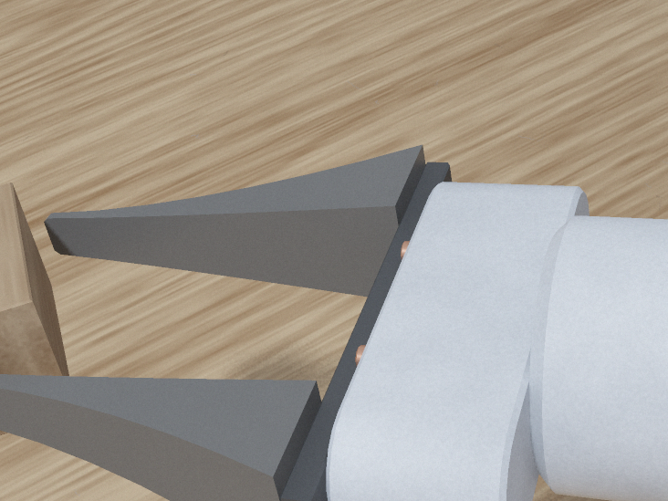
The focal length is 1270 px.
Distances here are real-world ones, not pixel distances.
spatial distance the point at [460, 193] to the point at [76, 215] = 9.8 centimeters
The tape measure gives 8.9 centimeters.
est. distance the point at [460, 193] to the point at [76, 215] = 8.9 centimeters
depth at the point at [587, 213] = 26.1 centimeters
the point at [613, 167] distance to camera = 56.2 centimeters
